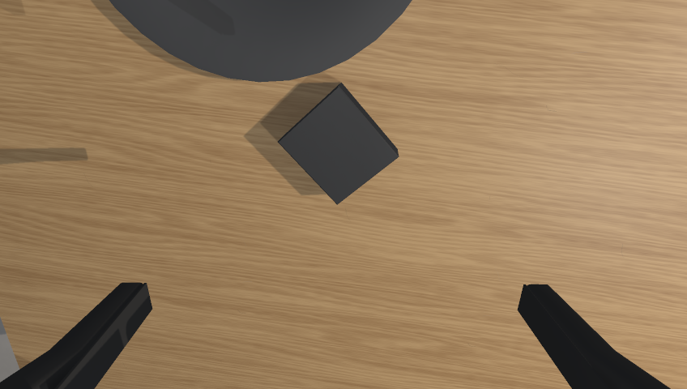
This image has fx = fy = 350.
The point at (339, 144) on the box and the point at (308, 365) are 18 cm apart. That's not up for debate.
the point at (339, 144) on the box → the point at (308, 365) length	18 cm
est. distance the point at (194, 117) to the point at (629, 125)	23 cm
